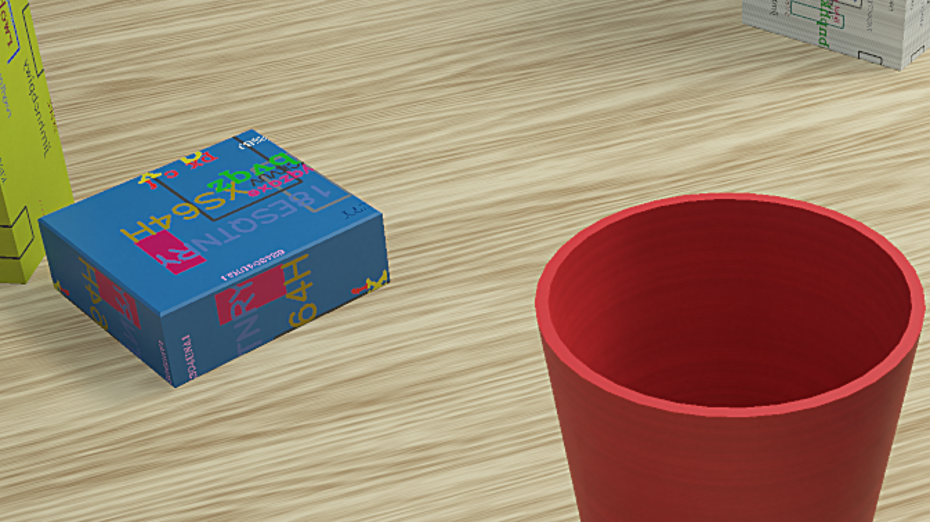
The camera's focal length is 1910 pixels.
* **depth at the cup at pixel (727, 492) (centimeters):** 40.9
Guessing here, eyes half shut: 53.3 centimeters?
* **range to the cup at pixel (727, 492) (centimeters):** 40.9
